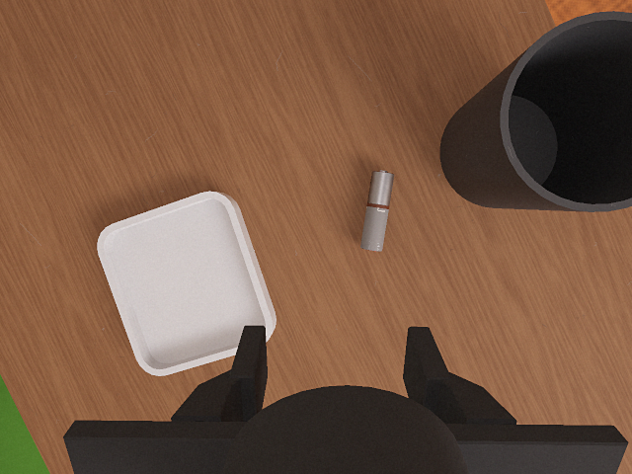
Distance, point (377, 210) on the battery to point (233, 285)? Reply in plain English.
Just about 110 mm.
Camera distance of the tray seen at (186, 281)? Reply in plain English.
The depth is 278 mm.
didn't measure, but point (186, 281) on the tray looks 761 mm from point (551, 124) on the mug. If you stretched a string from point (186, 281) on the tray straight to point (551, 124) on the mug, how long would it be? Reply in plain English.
It comes to 258 mm.
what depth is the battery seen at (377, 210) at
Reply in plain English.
251 mm or so.
